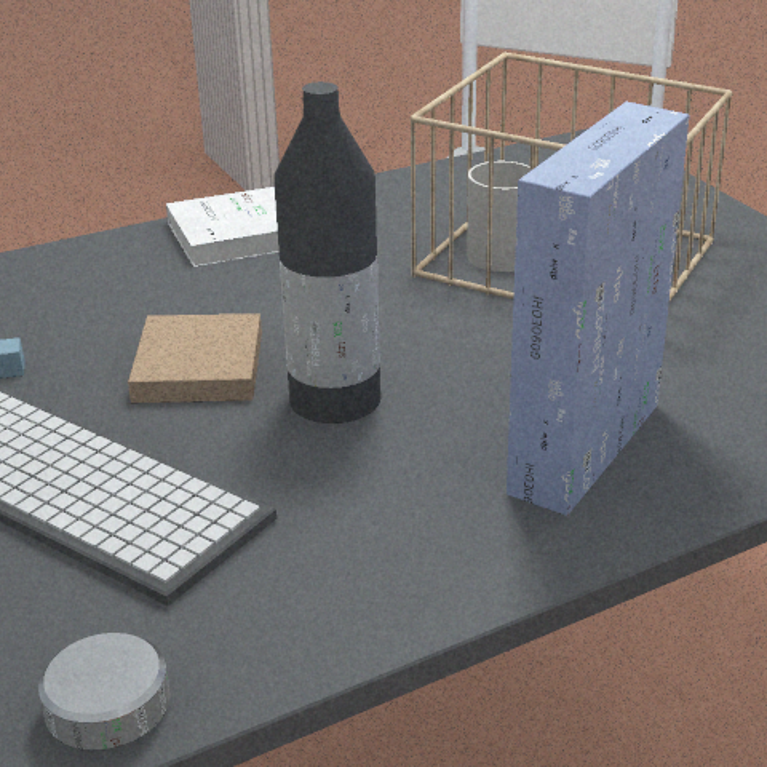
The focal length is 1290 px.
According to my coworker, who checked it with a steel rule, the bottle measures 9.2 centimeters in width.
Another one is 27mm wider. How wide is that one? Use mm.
119mm.

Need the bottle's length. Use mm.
345mm.

